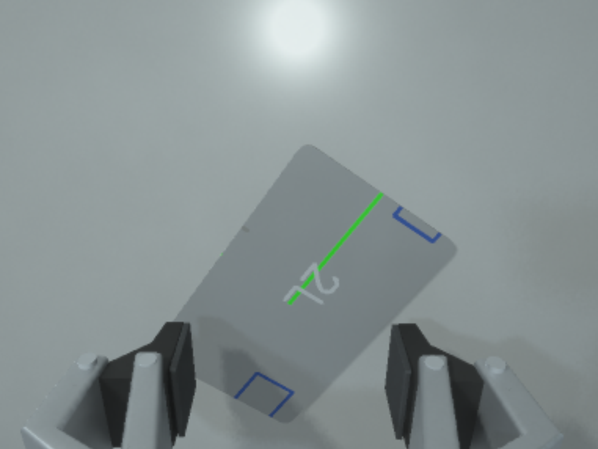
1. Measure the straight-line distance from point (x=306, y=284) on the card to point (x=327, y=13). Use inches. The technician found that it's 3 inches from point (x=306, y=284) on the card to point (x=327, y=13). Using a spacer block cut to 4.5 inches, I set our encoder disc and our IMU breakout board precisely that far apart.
3 inches
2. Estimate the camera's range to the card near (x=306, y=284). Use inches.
The camera is 6.2 inches from the card near (x=306, y=284).
